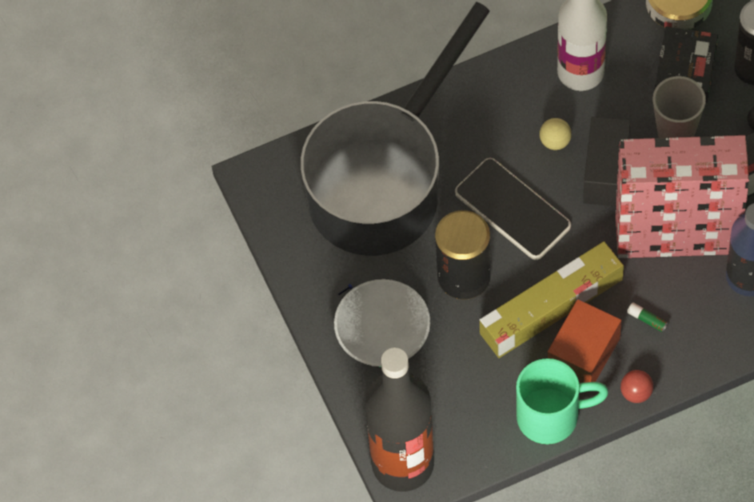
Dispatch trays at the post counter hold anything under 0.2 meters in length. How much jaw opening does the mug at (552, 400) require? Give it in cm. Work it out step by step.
Distance ≈ 409.0 cm
Opposite edges: (520, 428), (574, 373)
Apparent span = √((574 - 520)² + (428 - 373)²) = 77 px
Focal length ≈ 3400 px
Actual span = distance · apparent span / focal length = 409.0 · 77 / 3400 = 9.3 cm
